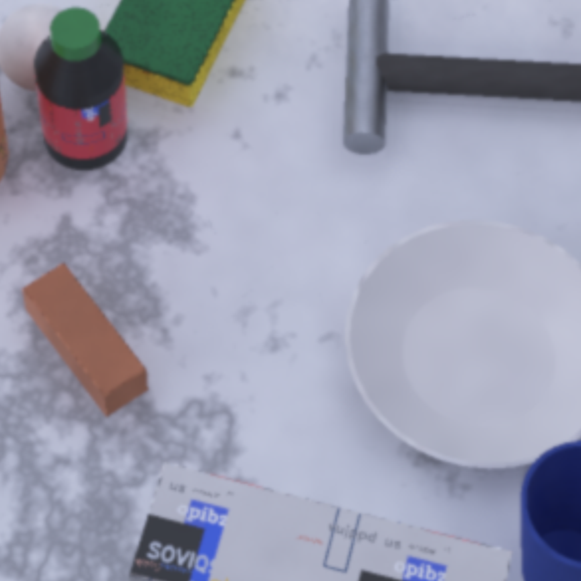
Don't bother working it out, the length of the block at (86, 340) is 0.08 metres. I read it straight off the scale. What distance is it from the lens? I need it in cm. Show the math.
Physical span ~ 8.0 cm (as stated)
Edge pixels: (40, 278), (131, 400)
Apparent span = sqrt((131 - 40)**2 + (400 - 278)**2) = 152 px
Focal length ~ 2180 px
Depth = focal length * physical span / apparent span = 2180 * 8.0 / 152 = 114.7 cm
